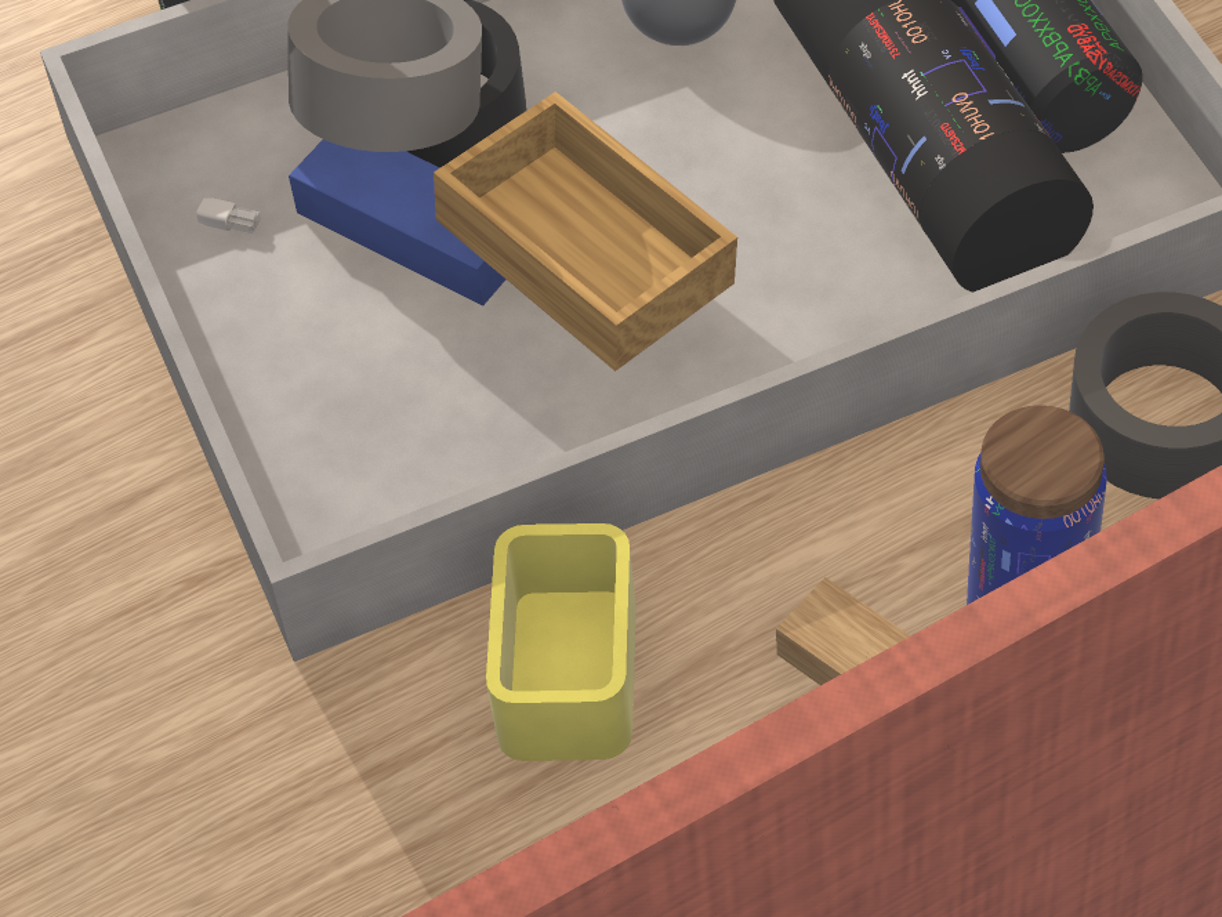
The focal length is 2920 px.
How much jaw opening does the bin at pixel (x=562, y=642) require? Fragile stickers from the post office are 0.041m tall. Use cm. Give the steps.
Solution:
Depth: about 144.4 cm
Endpoints: (489, 642), (634, 642)
Size in pixels = 634 - 489 = 145 px
True size = depth * size in pixels / focal length = 144.4 * 145 / 2920 = 7.2 cm
